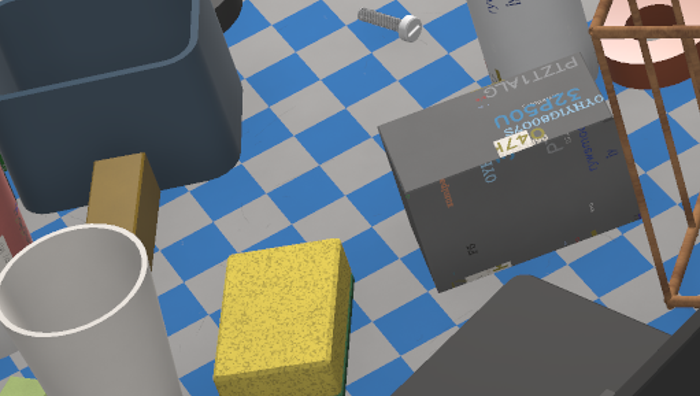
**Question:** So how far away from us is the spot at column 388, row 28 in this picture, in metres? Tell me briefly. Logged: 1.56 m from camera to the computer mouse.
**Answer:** Roughly 2.03 m.

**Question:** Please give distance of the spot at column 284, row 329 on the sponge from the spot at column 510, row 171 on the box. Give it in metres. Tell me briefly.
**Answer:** 0.14 m or so.

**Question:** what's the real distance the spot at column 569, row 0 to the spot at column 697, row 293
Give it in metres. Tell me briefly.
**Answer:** It comes to 0.2 m.

